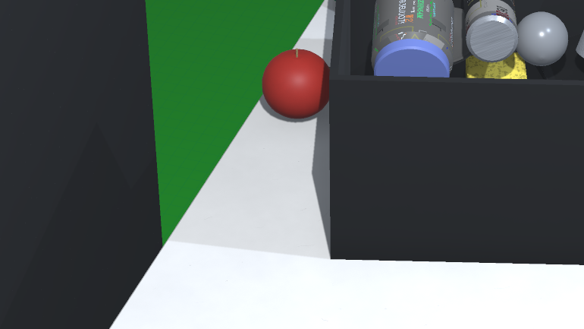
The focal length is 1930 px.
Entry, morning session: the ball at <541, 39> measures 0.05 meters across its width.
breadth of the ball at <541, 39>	0.05 meters.
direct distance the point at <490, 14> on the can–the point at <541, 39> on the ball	0.07 meters.
